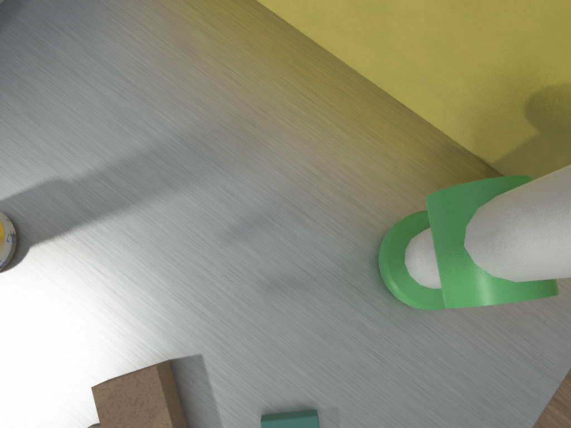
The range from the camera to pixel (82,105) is 25 inches.
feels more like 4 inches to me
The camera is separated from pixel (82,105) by 25 inches.
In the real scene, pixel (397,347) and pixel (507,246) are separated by 12 inches, point to point.
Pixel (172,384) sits 23 inches from the camera.
